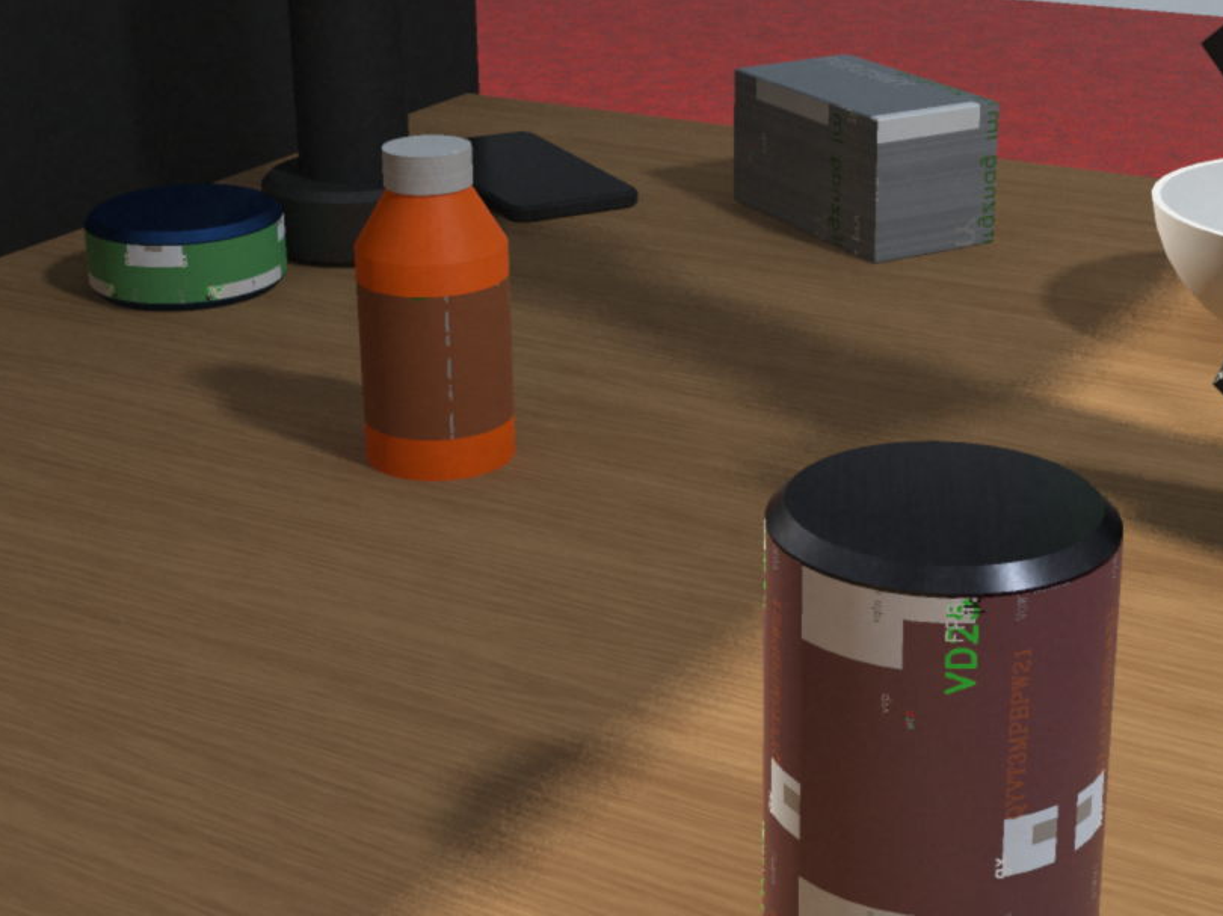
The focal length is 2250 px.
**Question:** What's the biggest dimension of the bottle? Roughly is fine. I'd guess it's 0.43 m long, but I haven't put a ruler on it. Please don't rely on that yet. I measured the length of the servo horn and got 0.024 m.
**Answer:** 0.12 m

